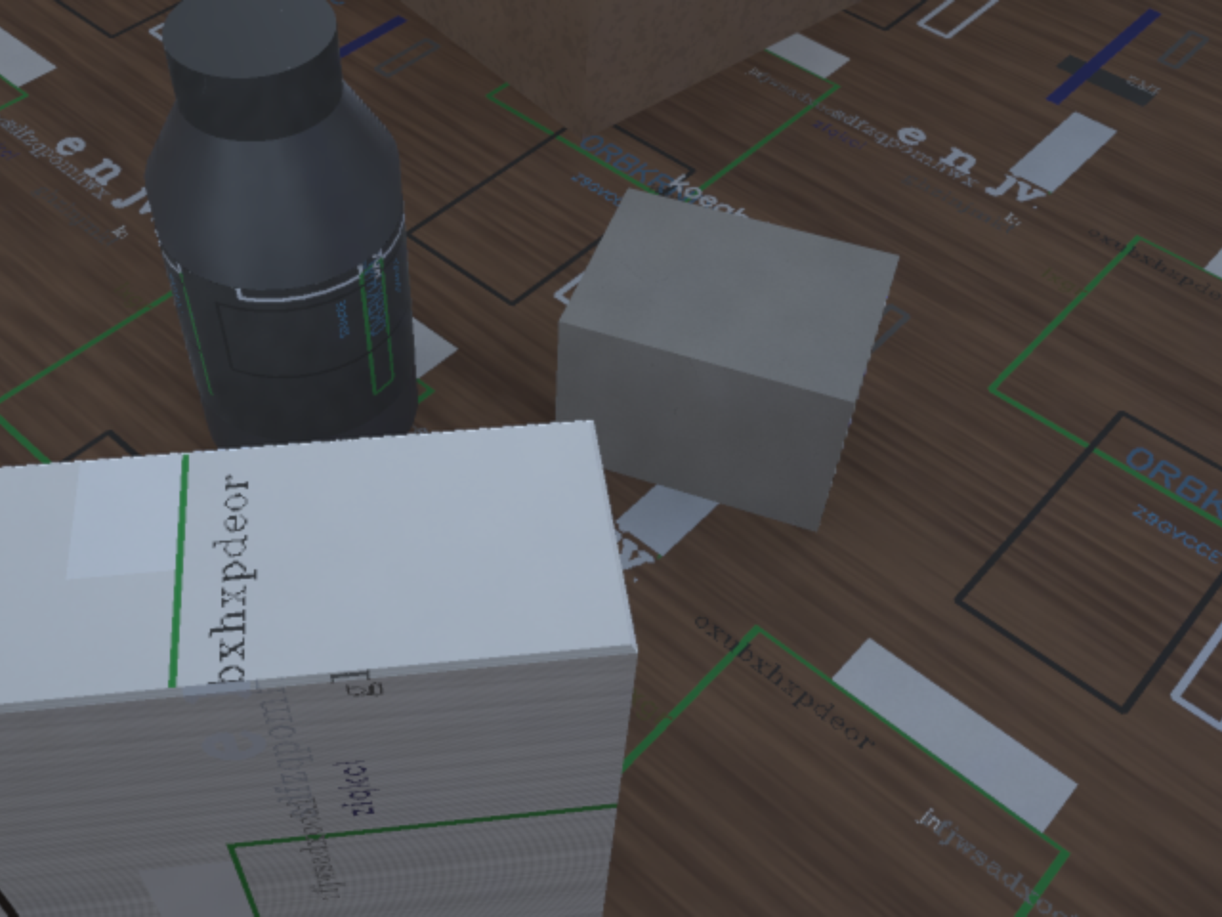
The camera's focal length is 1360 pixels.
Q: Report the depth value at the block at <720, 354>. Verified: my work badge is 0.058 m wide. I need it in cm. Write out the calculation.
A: True span ~ 6.0 cm
Opposite edges: (567, 307), (858, 394)
Span in pixels = sqrt((858 - 567)**2 + (394 - 307)**2) = 304 px
Depth = focal length * true span / span in pixels = 1360 * 6.0 / 304 = 26.8 cm
